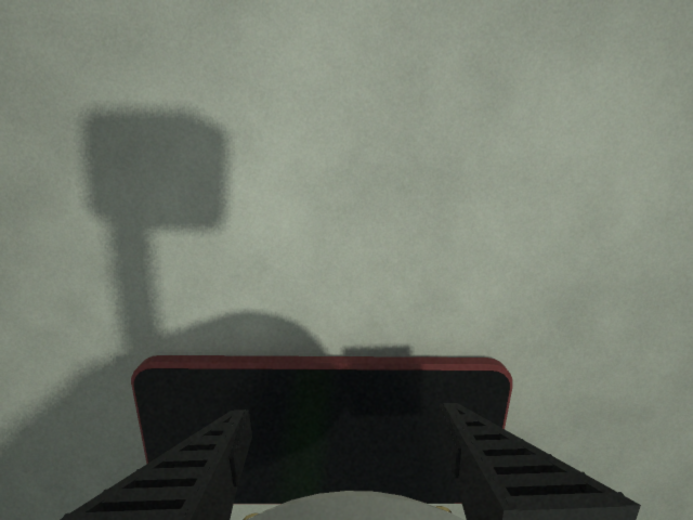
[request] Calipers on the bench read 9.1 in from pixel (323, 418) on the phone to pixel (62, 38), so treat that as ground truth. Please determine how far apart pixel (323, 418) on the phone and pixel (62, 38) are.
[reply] 9.1 in.
